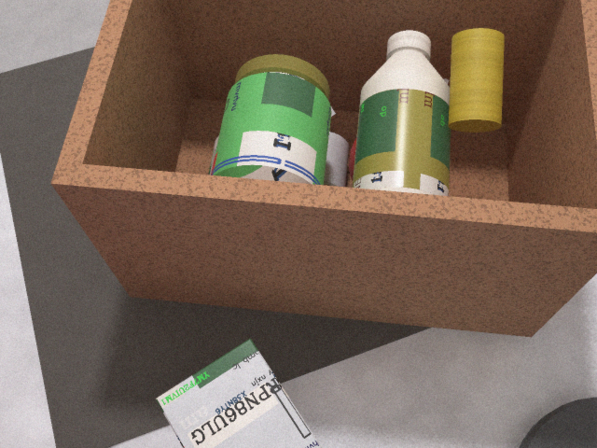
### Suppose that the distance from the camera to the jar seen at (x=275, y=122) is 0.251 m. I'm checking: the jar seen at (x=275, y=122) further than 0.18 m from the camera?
yes

